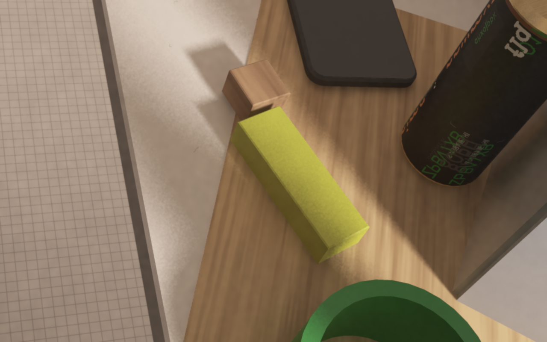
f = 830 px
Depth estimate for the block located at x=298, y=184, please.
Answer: Its depth is about 432 mm.
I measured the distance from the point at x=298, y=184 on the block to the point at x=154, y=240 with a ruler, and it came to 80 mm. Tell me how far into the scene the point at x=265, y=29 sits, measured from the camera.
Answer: The camera is 511 mm from the point at x=265, y=29.
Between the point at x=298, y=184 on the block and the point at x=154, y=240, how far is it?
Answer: 80 mm
